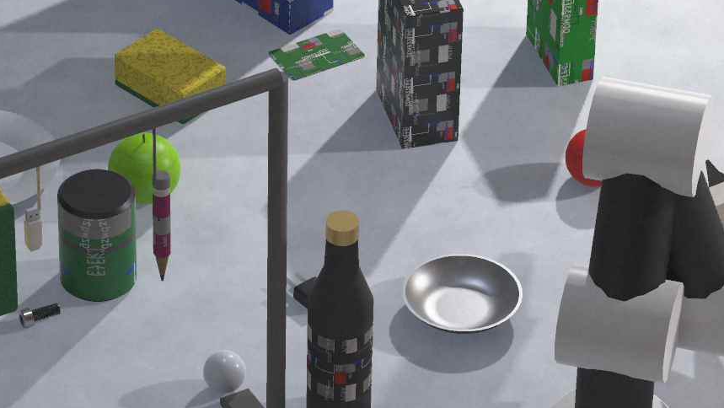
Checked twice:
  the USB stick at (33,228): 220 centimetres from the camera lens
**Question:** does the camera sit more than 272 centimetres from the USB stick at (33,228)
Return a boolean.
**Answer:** false

